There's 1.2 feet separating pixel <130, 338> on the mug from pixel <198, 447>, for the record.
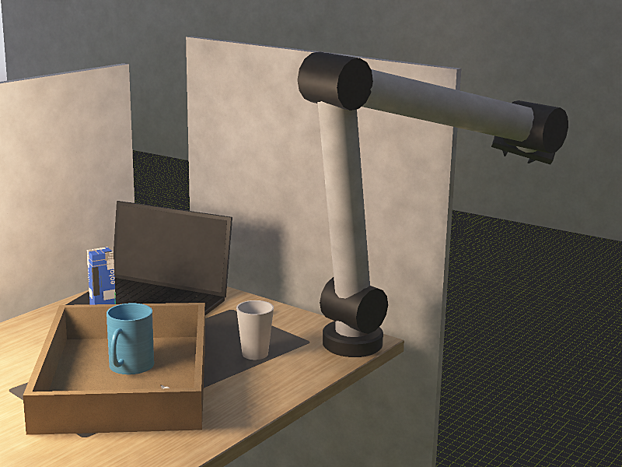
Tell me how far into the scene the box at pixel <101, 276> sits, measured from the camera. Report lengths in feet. 7.9
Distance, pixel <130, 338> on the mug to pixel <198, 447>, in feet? 1.2
